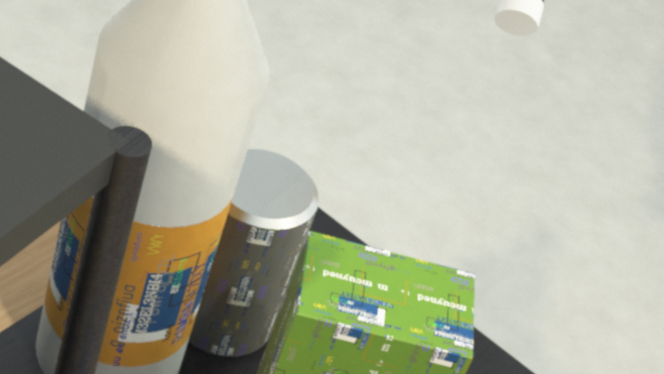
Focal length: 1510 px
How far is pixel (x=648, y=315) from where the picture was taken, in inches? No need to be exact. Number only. 97
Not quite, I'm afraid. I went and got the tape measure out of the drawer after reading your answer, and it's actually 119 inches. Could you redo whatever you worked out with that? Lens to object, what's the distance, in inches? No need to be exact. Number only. 119
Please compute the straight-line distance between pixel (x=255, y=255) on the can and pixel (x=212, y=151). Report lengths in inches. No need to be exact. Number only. 6
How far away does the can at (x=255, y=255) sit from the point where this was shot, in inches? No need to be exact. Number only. 42
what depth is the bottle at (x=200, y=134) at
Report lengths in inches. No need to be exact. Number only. 36
